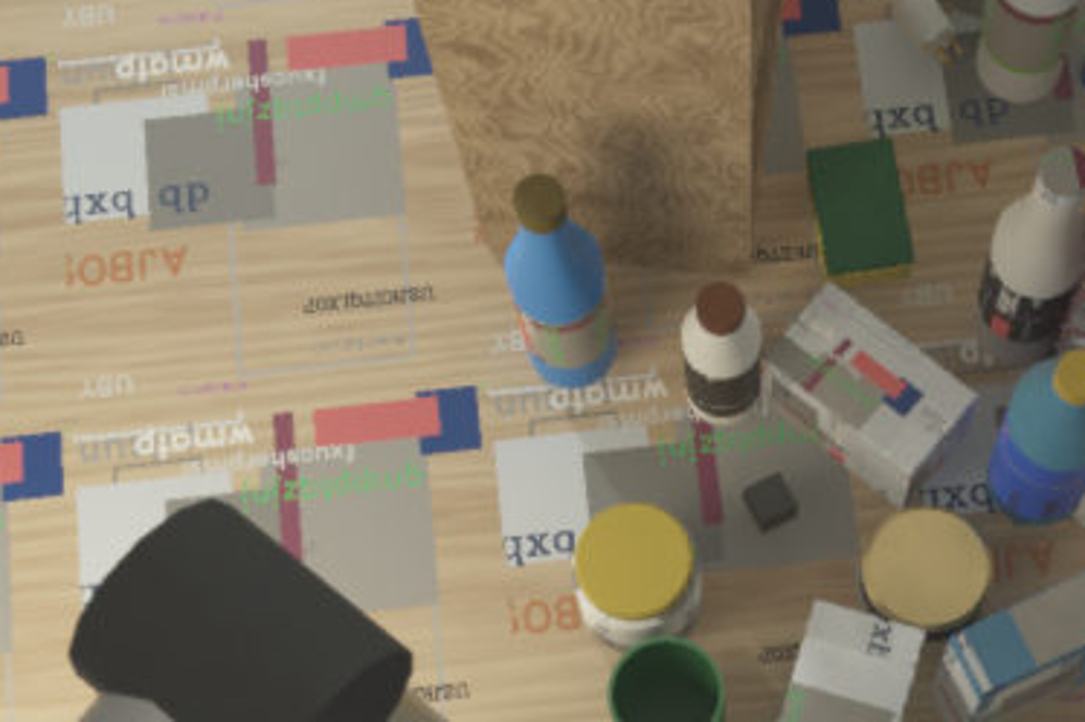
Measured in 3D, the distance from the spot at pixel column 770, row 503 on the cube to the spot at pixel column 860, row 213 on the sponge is 0.21 m.
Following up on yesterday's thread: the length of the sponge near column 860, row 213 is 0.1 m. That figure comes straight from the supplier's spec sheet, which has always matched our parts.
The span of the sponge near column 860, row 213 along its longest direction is 0.1 m.
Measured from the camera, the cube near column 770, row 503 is 1.39 m away.
